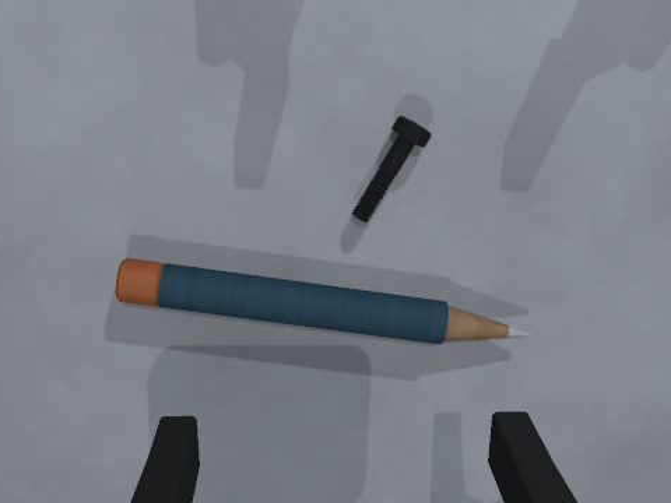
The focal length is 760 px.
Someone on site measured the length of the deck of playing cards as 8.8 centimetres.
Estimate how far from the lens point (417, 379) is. 25.7 centimetres
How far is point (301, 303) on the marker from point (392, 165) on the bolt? 5 centimetres
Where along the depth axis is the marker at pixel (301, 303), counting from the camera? 23.2 centimetres
